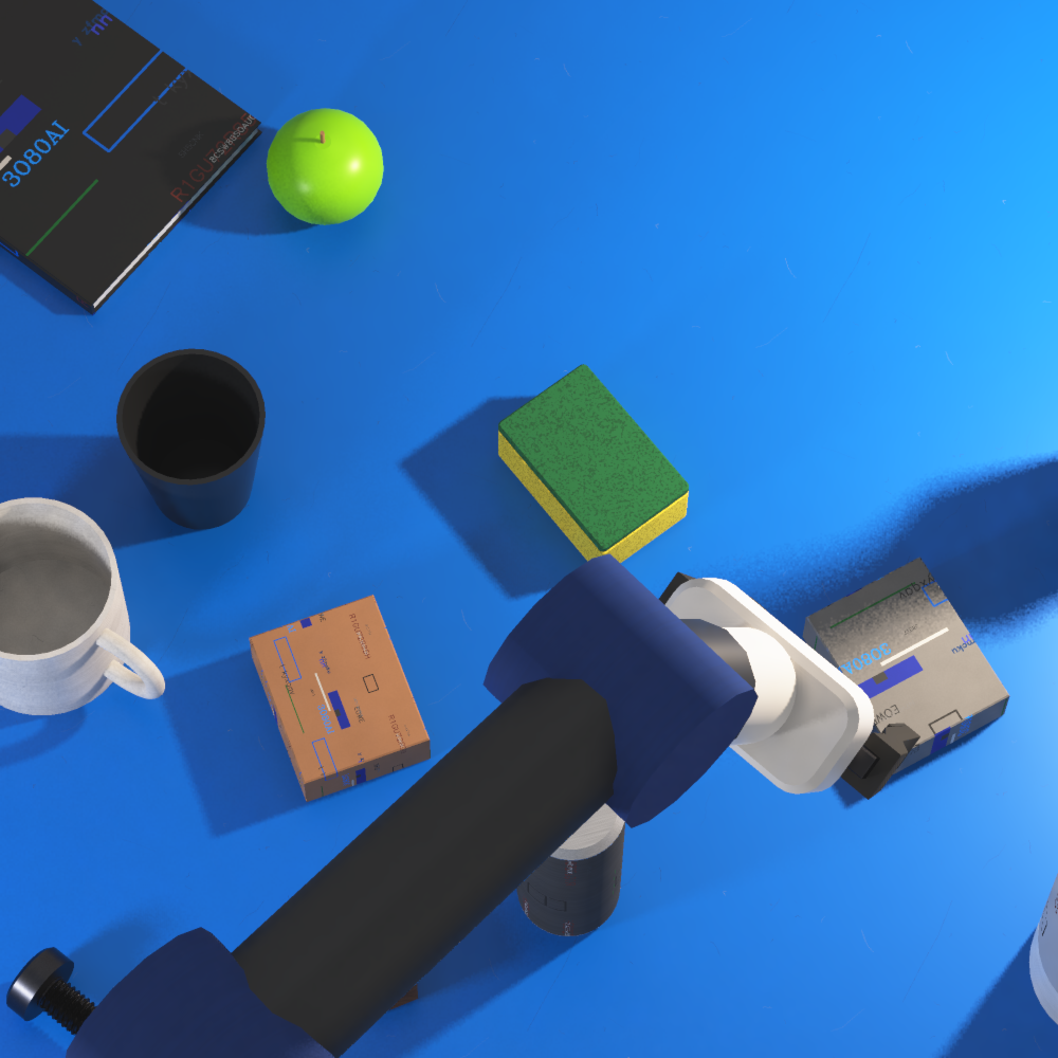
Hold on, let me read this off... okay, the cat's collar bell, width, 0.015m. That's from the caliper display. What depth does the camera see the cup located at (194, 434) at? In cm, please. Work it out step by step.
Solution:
Real size ≈ 7.6 cm
Endpoints: (116, 422), (258, 451)
Size in the image = √((258 − 116)² + (451 − 422)²) = 145 px
Focal length ≈ 4300 px
Depth = focal length × real size / size in the image = 4300 × 7.6 / 145 = 225.4 cm
